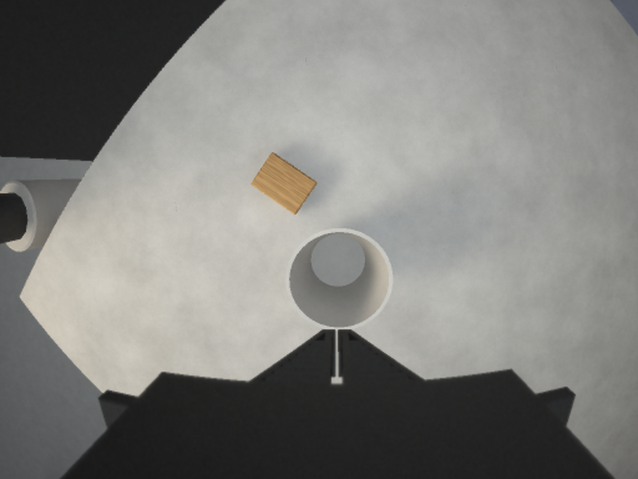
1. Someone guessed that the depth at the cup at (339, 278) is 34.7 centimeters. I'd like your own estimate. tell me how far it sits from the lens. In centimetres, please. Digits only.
34.5
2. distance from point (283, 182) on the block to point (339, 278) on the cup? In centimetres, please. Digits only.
10.6
